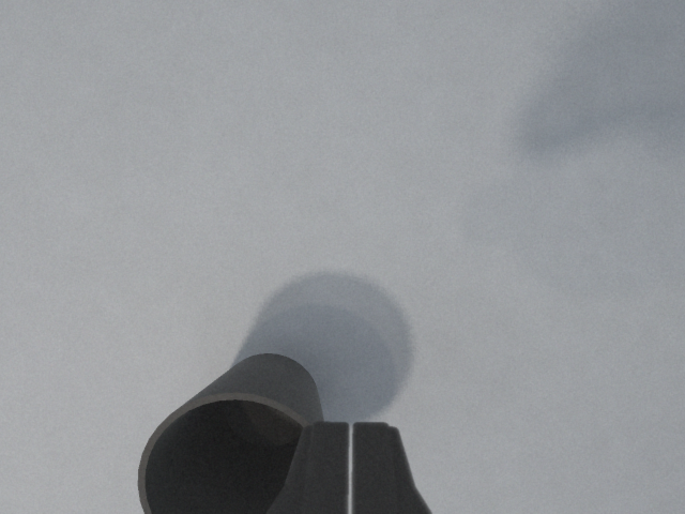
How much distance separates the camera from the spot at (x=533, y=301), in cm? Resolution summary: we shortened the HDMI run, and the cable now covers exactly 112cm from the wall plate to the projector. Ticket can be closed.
28

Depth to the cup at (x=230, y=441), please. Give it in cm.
28

